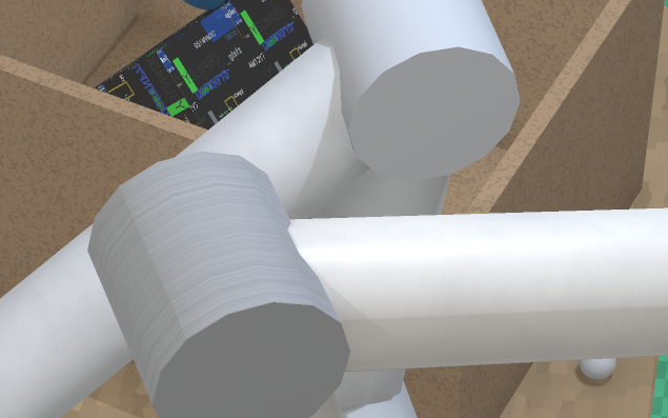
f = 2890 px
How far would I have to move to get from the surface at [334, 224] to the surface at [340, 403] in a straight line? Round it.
Roughly 0.3 metres.
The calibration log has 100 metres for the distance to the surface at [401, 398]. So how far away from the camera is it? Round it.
100 metres can't be right. It looks like about 1.6 metres.
